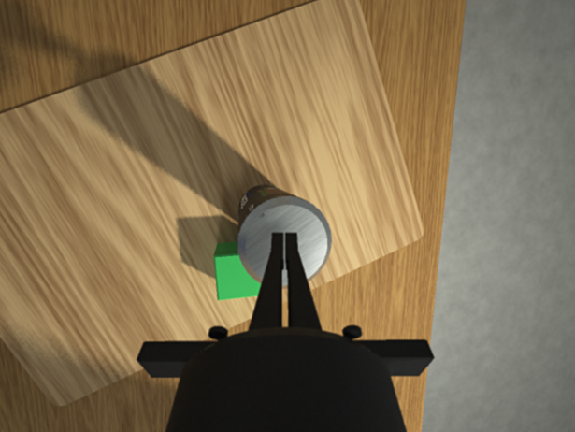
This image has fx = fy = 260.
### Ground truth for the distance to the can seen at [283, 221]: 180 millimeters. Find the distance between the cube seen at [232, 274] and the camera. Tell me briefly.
The depth is 303 millimeters.

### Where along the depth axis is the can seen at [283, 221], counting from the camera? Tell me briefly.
You said it's 180 millimeters.

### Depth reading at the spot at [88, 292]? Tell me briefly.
330 millimeters.

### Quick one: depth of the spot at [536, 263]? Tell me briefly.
1506 millimeters from the camera.

